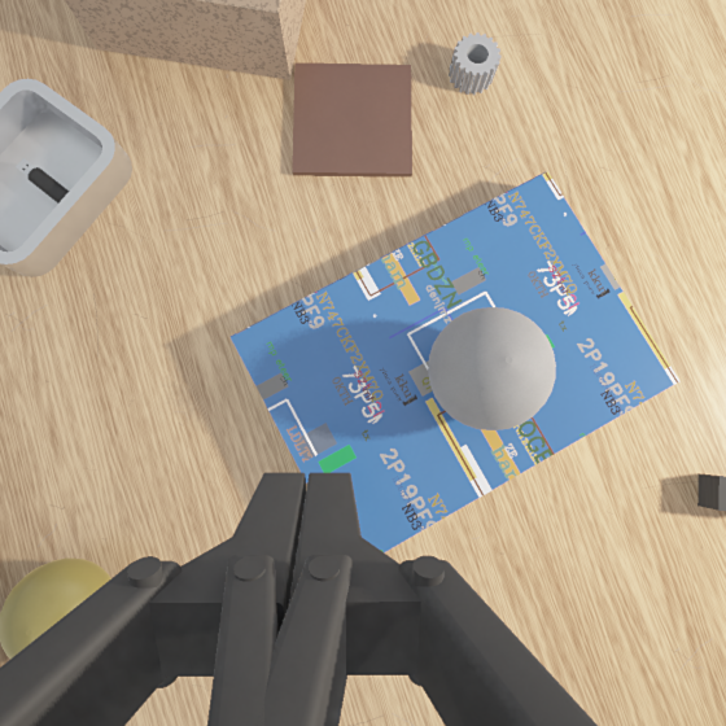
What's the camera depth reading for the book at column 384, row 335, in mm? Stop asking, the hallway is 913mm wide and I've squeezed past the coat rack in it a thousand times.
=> Approximately 311mm.
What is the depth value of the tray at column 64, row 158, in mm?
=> Approximately 345mm.
